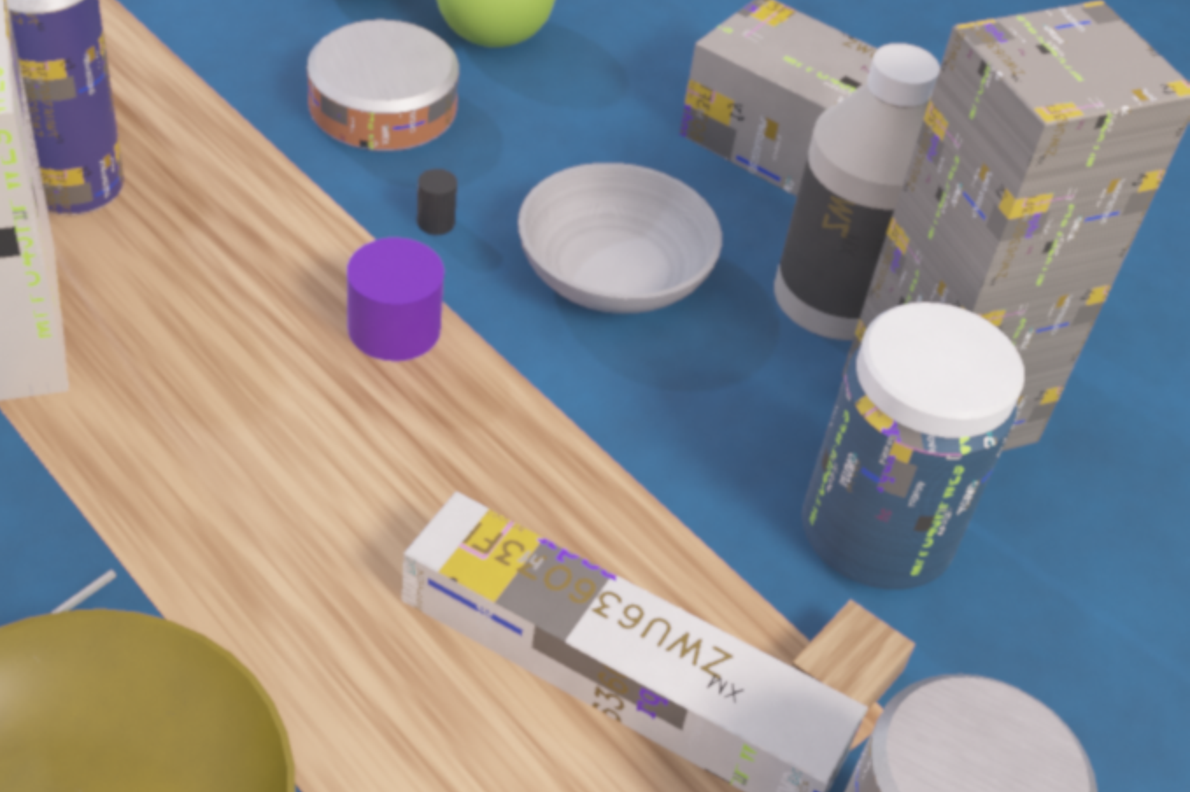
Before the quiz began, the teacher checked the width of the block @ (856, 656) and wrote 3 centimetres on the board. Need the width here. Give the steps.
Real span = 3.0 cm, as given
Answer: 3.0 cm
